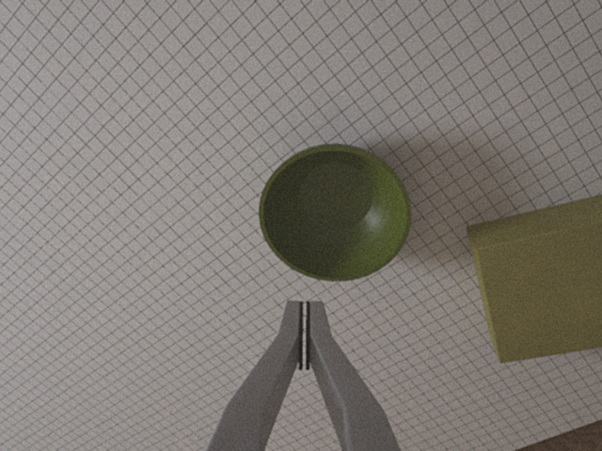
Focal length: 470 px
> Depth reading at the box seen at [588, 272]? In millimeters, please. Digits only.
294
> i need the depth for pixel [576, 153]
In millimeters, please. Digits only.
292
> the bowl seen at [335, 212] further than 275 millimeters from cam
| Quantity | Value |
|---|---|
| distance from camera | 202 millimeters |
no
